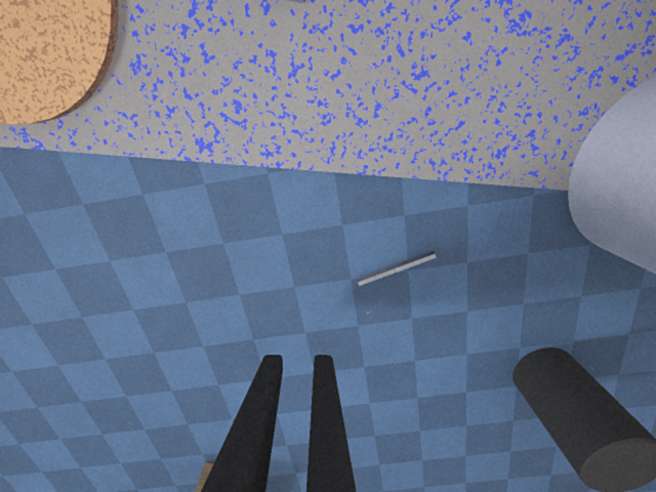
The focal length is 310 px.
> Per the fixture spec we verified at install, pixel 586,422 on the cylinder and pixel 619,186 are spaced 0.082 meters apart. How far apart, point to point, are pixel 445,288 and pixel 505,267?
Approx. 0.025 meters.
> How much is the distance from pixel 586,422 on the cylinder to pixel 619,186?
0.082 meters.
